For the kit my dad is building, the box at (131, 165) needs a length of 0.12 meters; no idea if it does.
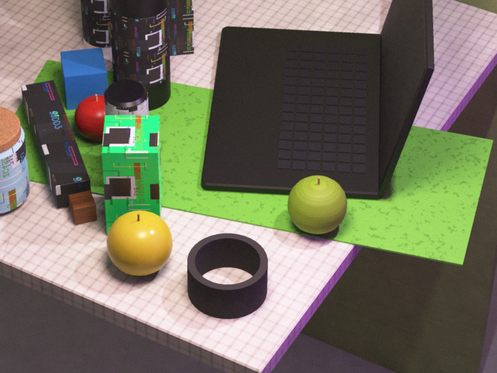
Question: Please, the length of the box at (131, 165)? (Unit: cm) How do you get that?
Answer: Depth ≈ 190.3 cm
Edge pixels: (130, 115), (133, 210)
Span in the image = sqrt((133 - 130)^2 + (210 - 115)^2) = 95 px
Focal length ≈ 1600 px
Real span = depth * span in the image / focal length = 190.3 * 95 / 1600 = 11.3 cm
